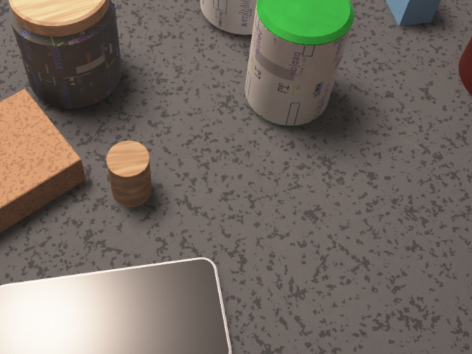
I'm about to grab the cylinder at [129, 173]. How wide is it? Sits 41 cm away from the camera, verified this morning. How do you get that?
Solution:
Depth = 41.0 cm, as given
Opposite edges: (109, 175), (150, 172)
Apparent size = sqrt((150 - 109)^2 + (175 - 172)^2) = 41 px
Focal length: about 620 px
Real size = depth * apparent size / focal length = 41.0 * 41 / 620 = 2.7 cm
